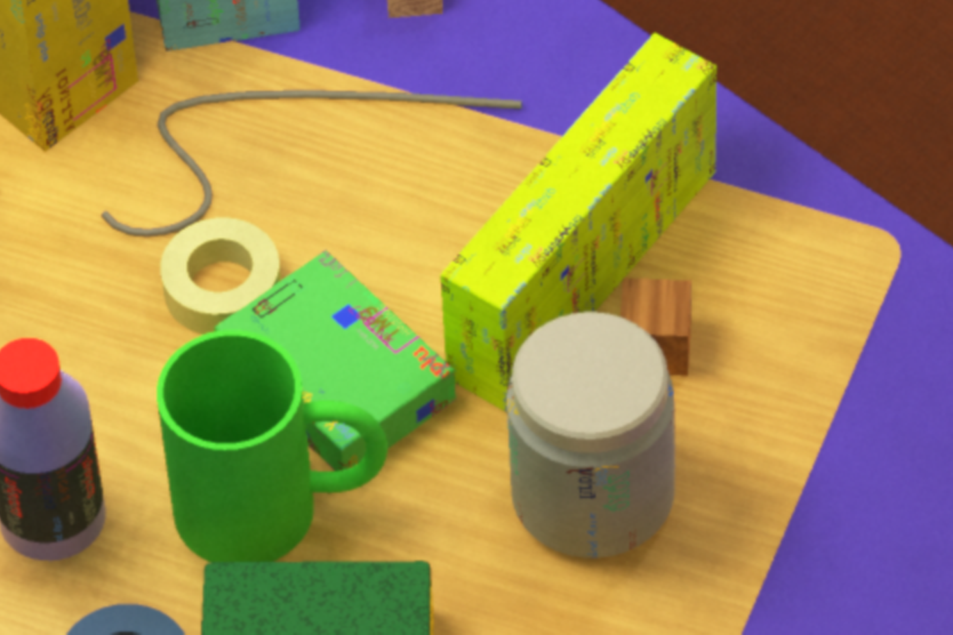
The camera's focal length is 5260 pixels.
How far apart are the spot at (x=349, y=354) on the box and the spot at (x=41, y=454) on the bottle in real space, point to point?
17 cm

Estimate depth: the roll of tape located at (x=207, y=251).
253 cm

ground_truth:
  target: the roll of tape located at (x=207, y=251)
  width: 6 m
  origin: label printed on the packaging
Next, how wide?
It looks closer to 6 cm, so I'd double-check that 6 m.

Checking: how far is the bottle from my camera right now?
238 cm

